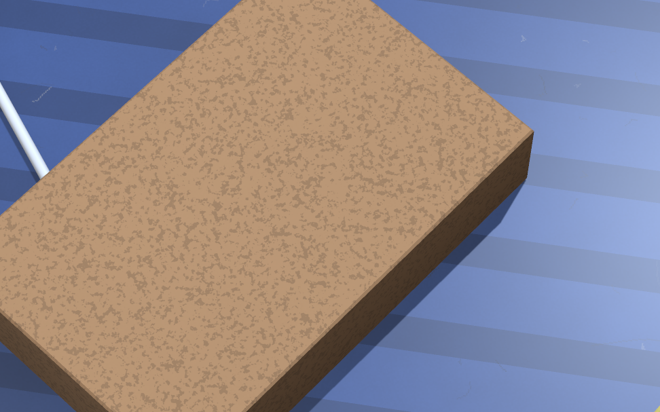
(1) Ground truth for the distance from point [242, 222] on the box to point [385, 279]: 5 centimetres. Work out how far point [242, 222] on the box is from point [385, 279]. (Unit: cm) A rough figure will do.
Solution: 5 centimetres
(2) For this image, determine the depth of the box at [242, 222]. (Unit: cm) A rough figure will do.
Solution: 76 centimetres
